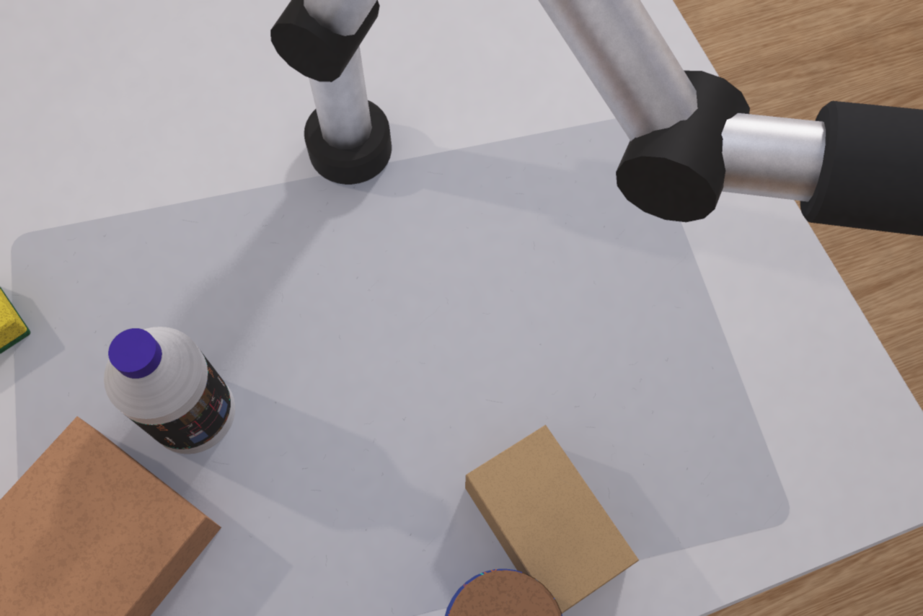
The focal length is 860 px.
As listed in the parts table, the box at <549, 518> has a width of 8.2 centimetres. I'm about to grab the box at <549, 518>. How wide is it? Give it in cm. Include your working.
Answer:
Actual size = 8.2 cm (your figure)
So the width is 8.2 cm.
